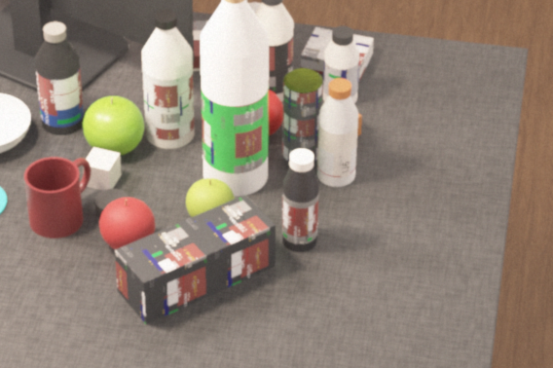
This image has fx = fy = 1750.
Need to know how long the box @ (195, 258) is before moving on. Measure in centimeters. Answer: 21
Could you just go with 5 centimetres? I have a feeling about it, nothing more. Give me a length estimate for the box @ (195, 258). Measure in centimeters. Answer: 21
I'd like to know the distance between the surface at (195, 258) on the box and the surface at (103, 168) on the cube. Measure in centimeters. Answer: 25
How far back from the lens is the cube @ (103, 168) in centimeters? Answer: 236
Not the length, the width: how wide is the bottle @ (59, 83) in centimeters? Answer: 6
